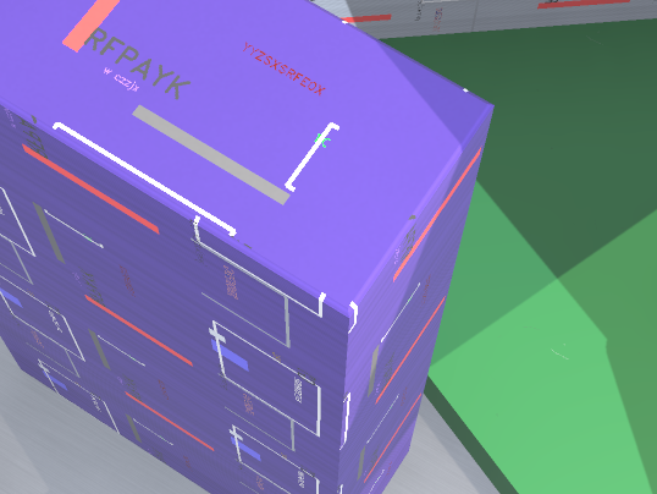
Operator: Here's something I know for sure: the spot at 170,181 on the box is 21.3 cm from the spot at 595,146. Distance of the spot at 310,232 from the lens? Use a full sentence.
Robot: The range from the camera to the spot at 310,232 is 18.1 cm.
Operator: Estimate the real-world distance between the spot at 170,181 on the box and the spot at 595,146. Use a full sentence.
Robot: Measured point to point, the spot at 170,181 on the box and the spot at 595,146 are 21.3 cm apart.
